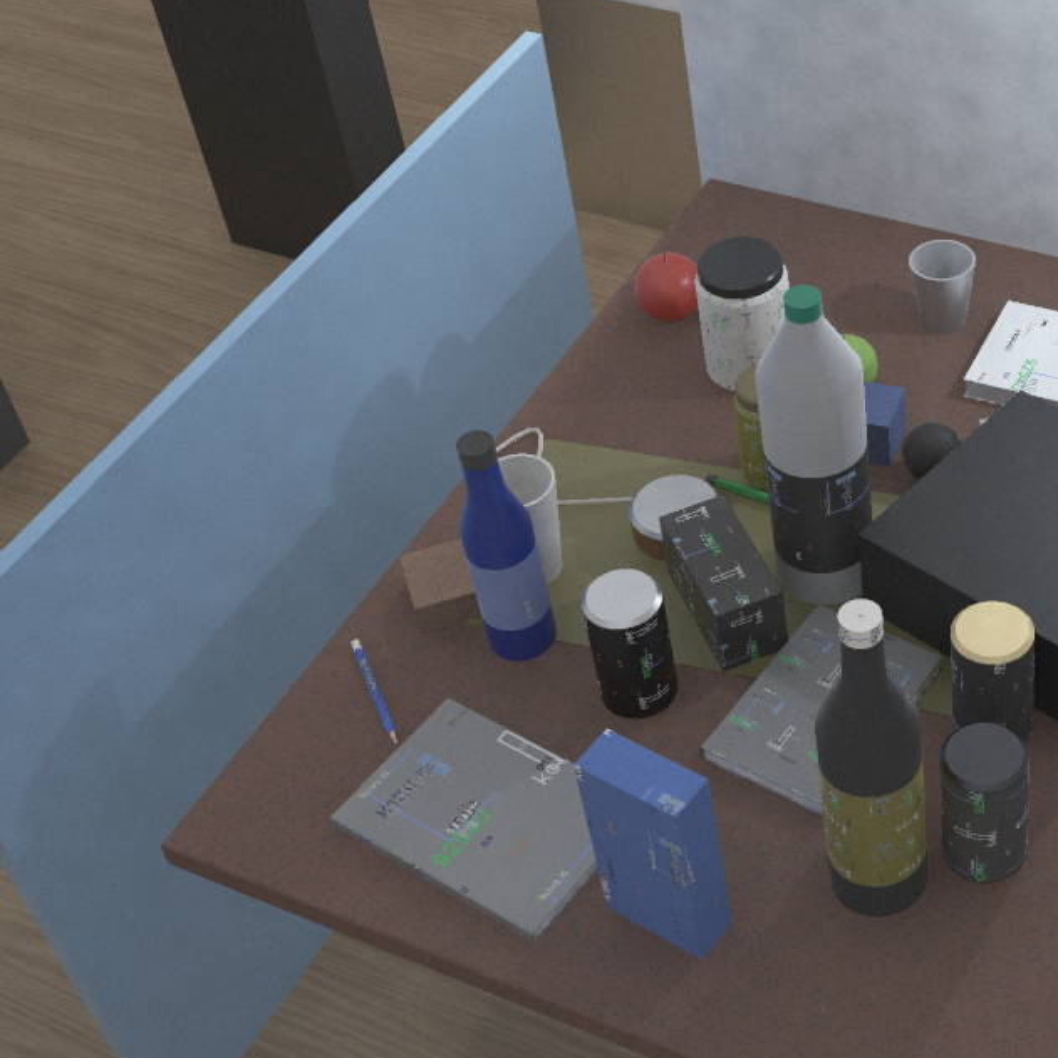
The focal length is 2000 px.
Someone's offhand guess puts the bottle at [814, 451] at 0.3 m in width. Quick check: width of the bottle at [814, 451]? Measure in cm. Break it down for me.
Distance from the camera ≈ 165.1 cm
Edges: (763, 448), (865, 441)
Size in pixels = √((865 - 763)² + (448 - 441)²) = 102 px
Actual size = distance from the camera × size in pixels / focal length = 165.1 × 102 / 2000 = 8.4 cm
